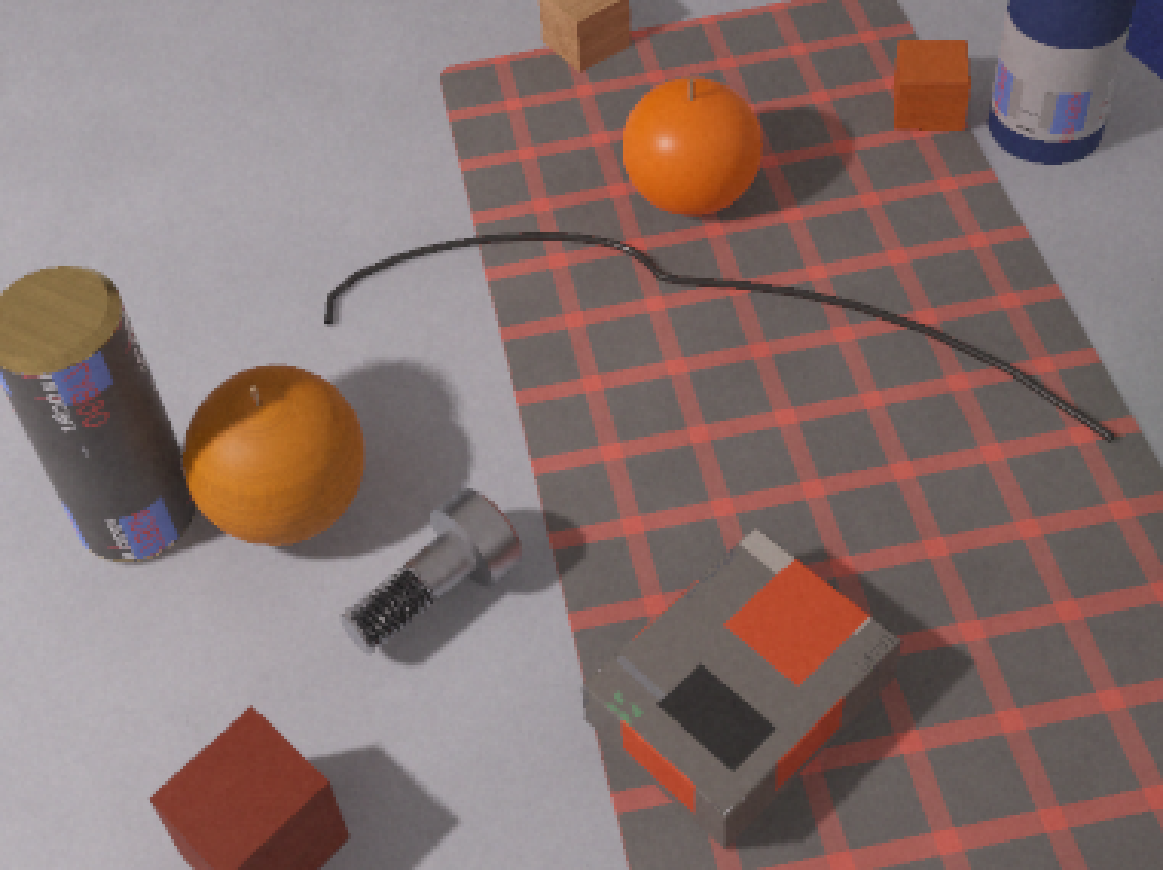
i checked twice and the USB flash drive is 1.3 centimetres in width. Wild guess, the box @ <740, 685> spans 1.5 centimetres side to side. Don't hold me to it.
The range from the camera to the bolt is 64 centimetres.
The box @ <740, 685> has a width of 9.8 centimetres.
